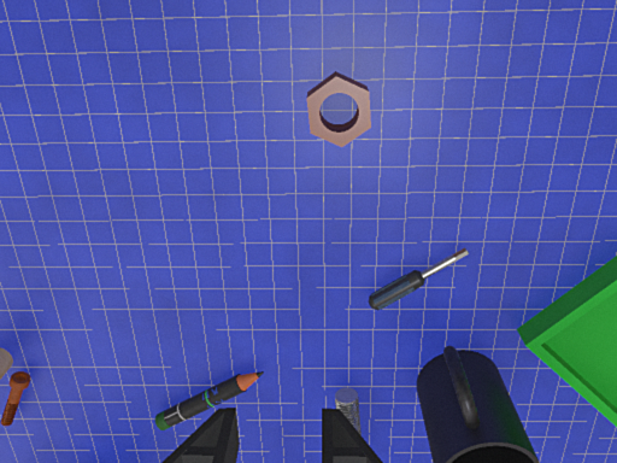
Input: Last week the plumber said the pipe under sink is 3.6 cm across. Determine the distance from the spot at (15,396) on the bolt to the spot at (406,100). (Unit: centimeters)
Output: Straight line: 40 cm.
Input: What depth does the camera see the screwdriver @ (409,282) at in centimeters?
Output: Approximately 38.6 cm.
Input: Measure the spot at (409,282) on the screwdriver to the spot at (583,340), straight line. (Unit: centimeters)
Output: The distance is about 15.6 cm.
